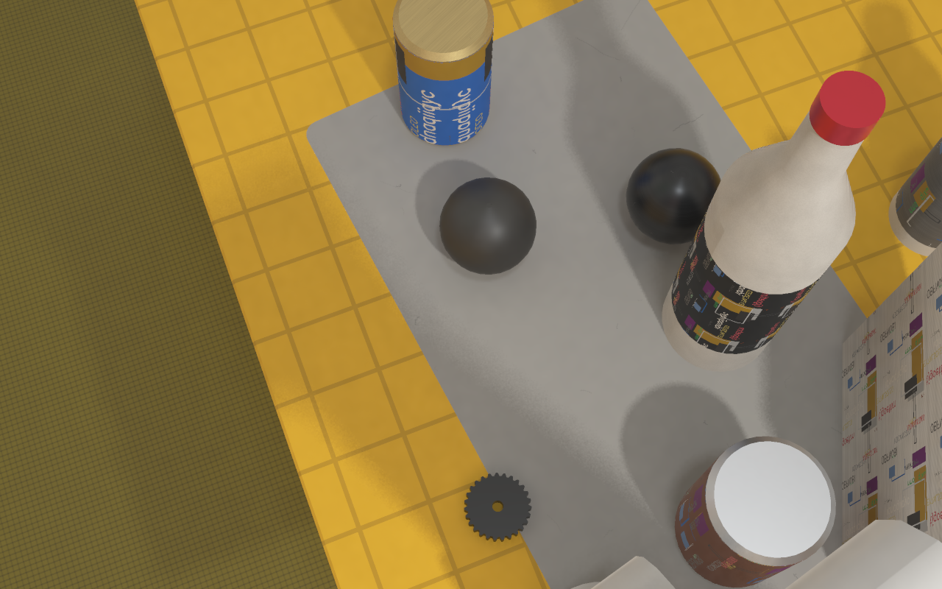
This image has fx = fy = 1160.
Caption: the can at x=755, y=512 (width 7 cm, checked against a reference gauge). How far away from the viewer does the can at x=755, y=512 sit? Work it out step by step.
Actual size = 7.0 cm, as given
Edges: (708, 468), (800, 560)
Size in the image = sqrt((800 - 708)^2 + (560 - 468)^2) = 130 px
Distance from the camera = focal length * actual size / size in the image = 1160 * 7.0 / 130 = 62.5 cm
